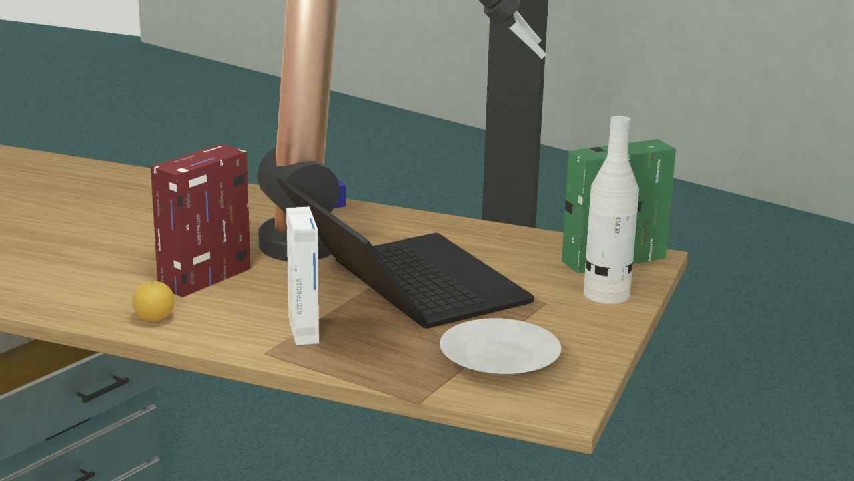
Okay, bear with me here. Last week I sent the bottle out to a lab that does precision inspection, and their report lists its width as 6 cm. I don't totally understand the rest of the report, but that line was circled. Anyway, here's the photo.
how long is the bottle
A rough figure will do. 25 cm.
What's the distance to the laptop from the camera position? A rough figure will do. The camera is 187 cm from the laptop.
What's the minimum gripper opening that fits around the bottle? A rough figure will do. The answer is 6 cm.
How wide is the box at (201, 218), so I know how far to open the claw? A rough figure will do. 13 cm
